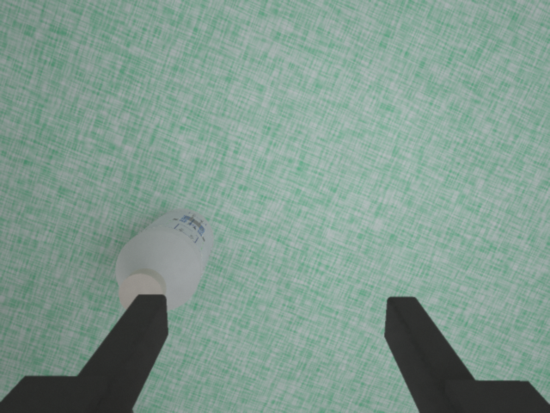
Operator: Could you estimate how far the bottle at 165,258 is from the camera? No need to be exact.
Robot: Roughly 12 inches
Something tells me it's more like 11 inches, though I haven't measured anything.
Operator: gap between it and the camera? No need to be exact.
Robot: Roughly 12 inches
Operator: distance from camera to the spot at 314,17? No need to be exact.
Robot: Roughly 17 inches
